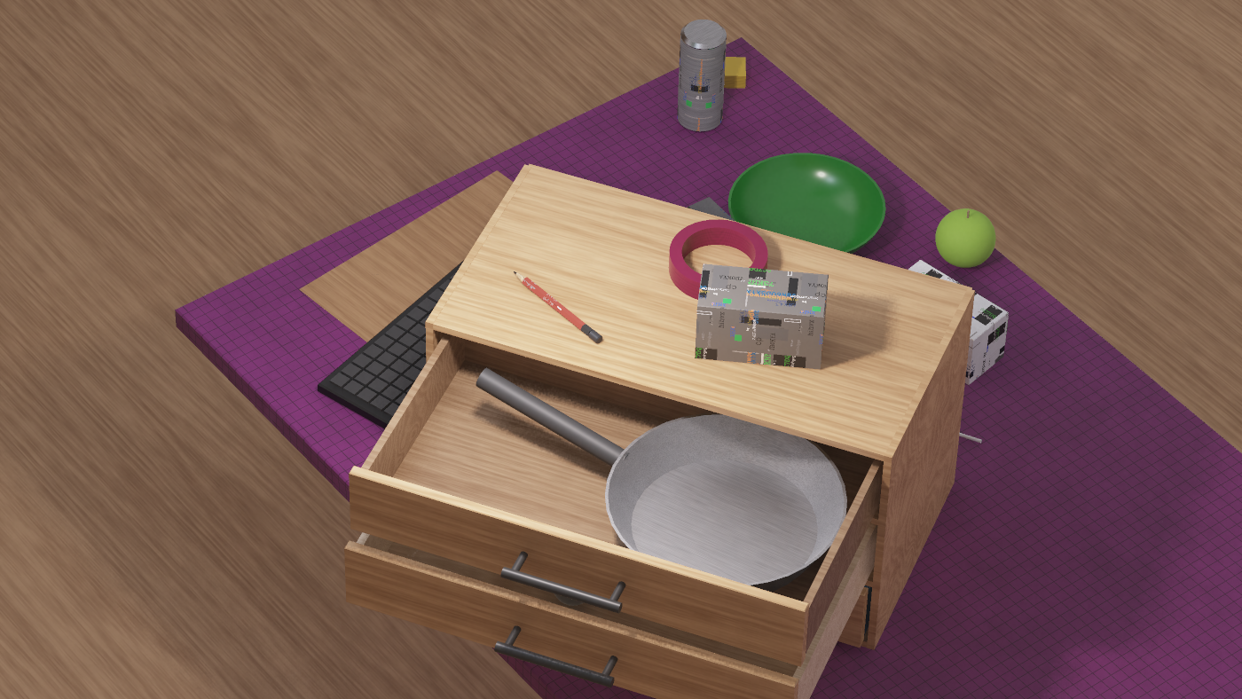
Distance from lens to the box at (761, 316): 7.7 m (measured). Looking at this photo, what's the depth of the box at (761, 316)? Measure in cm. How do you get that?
Depth ≈ 770.0 cm (your figure)
No estimate is needed, so the answer is 770.0 cm.
